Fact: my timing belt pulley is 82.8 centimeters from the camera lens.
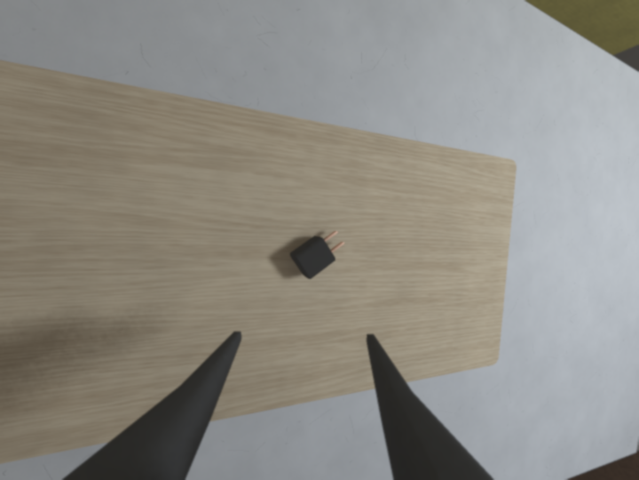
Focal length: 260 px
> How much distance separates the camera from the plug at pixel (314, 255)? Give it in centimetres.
22.8 centimeters
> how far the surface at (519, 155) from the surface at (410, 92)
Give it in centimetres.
18.5 centimeters
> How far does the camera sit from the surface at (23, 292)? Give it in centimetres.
18.1 centimeters
